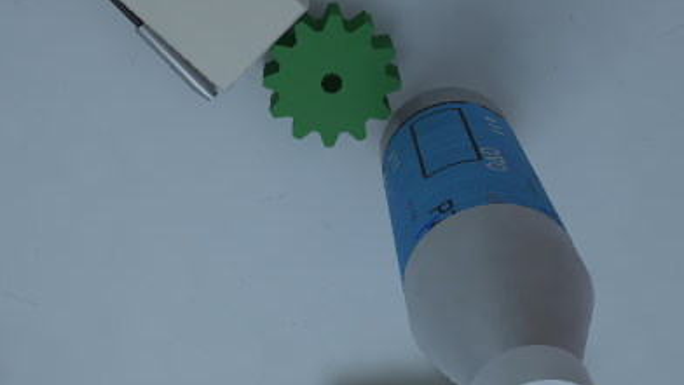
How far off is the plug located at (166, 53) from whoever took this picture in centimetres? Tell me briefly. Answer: Approximately 31.5 cm.
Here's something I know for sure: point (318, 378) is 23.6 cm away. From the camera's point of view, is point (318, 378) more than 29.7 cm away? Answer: Nope.
